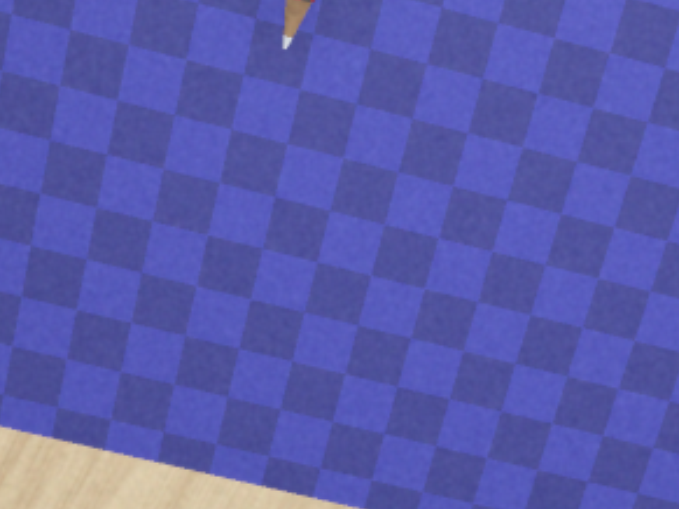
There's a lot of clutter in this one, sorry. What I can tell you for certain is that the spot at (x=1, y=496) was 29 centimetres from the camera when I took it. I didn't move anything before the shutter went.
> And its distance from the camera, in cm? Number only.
29
